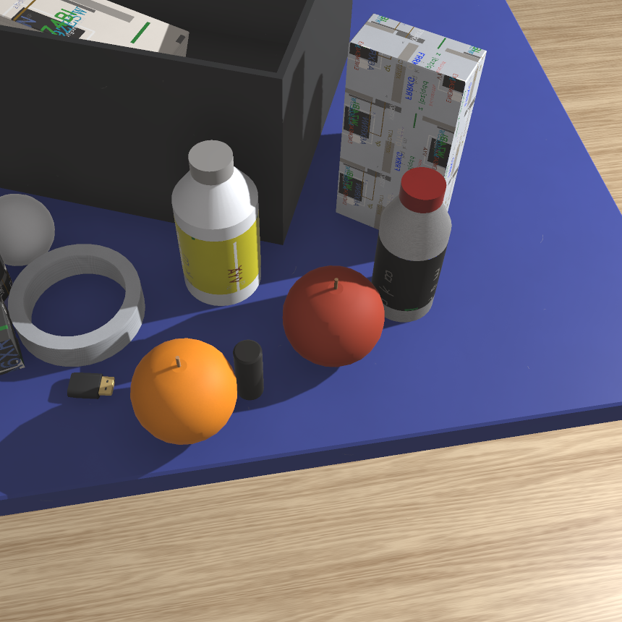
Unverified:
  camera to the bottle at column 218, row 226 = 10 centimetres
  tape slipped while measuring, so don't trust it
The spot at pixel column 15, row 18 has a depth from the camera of 62 centimetres.
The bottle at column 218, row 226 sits 55 centimetres from the camera.
